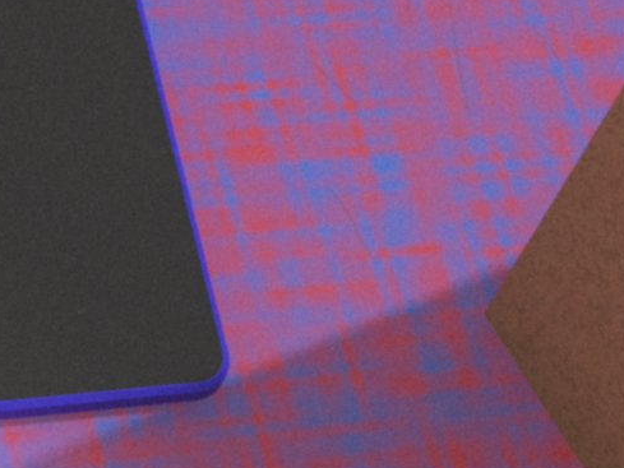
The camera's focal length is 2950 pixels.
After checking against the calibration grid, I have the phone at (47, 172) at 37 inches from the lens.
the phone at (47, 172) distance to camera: 37 inches.
